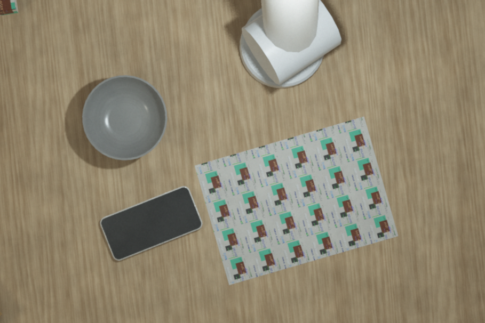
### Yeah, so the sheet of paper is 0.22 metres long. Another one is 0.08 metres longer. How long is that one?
0.3 metres

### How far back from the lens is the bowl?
1.37 metres

